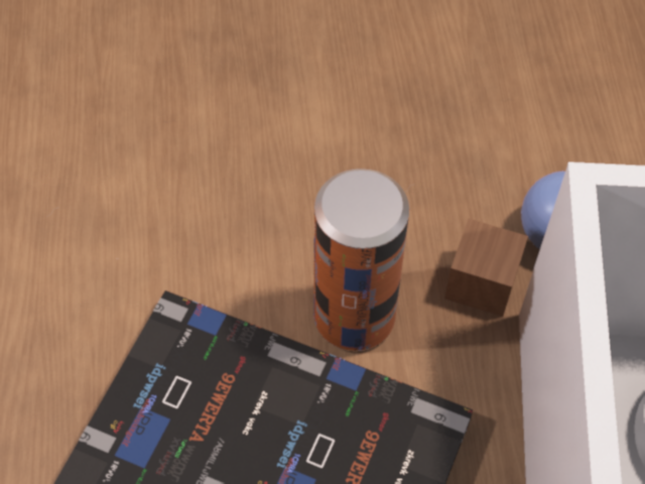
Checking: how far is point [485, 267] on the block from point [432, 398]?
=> Approximately 90 mm.
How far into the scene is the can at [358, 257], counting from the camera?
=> Approximately 636 mm.
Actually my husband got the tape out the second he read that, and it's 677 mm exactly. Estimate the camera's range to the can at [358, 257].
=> 677 mm.
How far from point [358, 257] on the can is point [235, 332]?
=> Approximately 135 mm.
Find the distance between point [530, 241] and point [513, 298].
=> Approximately 51 mm.
